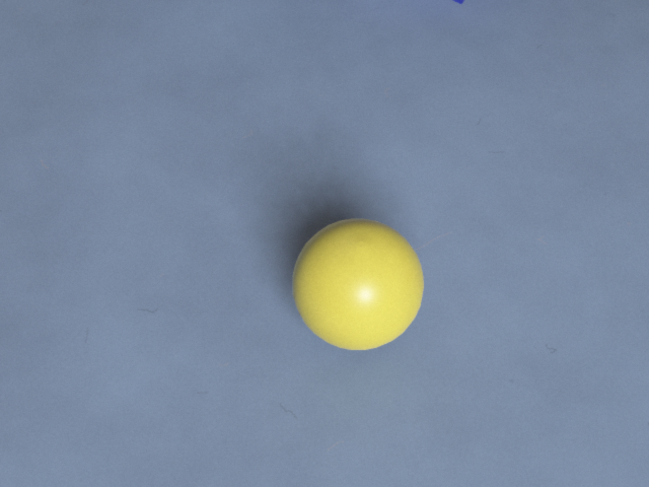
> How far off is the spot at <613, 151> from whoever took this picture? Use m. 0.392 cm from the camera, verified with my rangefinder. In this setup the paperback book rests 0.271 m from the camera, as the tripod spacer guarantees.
0.392 cm can't be right. It looks like about 0.392 m.
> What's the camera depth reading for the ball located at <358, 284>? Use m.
Depth: 0.308 m.
